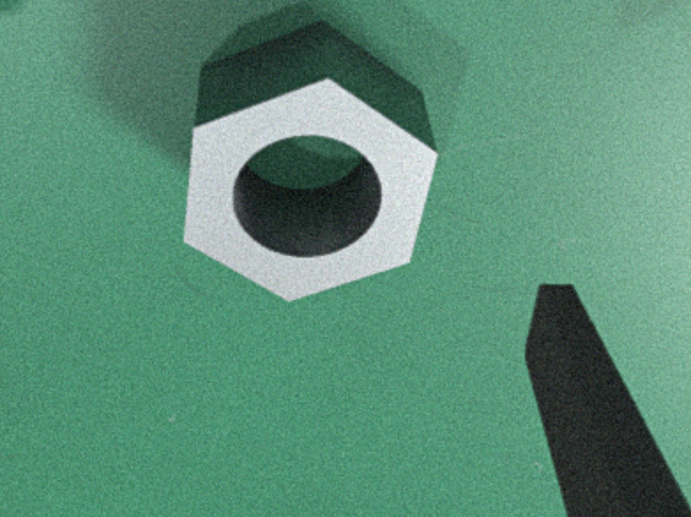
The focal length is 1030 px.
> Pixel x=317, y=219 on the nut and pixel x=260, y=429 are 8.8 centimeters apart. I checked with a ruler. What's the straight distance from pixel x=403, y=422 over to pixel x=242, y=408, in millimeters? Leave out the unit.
47
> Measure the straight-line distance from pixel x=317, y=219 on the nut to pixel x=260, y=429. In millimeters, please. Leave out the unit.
88
